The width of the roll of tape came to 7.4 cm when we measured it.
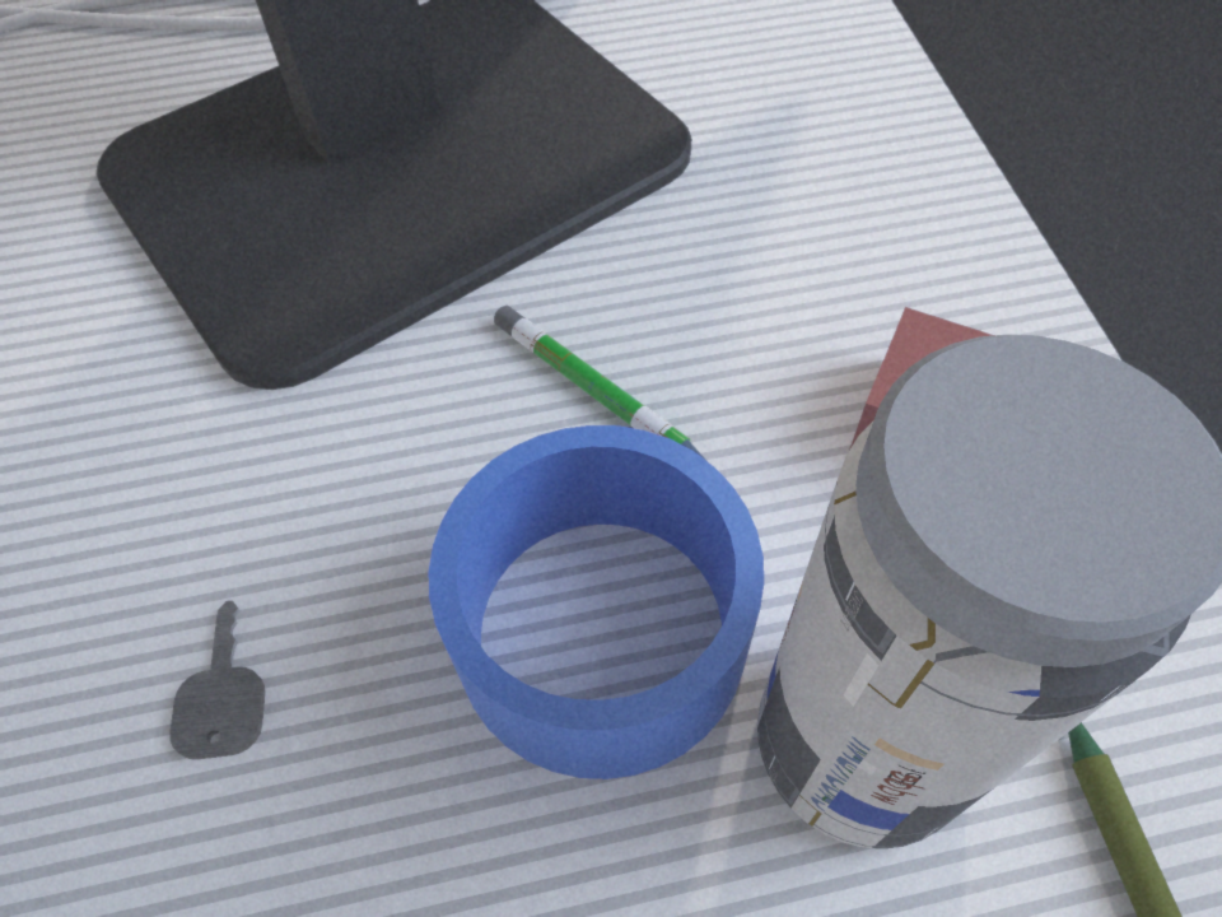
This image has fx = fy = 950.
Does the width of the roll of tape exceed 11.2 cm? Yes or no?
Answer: no
